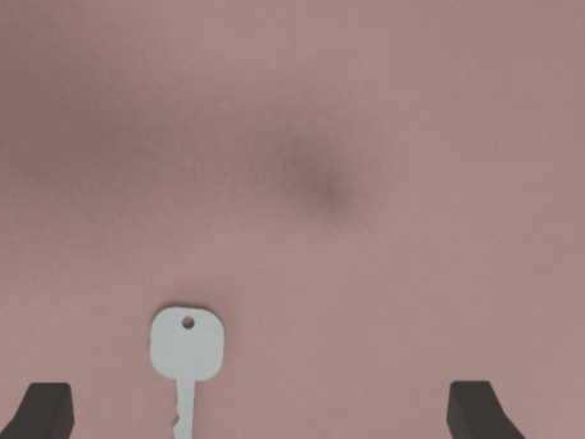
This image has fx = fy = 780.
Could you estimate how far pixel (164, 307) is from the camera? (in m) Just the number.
0.239

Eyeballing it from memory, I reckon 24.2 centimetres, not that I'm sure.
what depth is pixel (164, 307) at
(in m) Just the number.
0.239

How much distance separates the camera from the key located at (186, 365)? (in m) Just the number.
0.238

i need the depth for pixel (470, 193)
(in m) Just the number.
0.23

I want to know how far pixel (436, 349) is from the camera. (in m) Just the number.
0.236

